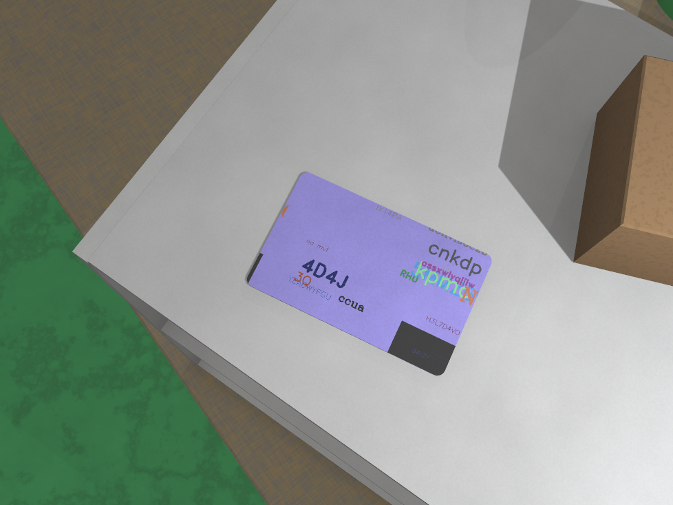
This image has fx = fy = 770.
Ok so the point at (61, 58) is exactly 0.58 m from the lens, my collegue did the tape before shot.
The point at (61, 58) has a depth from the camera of 0.58 m.
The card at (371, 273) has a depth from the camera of 0.26 m.
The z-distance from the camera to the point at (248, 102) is 0.27 m.
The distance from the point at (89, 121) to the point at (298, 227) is 0.36 m.
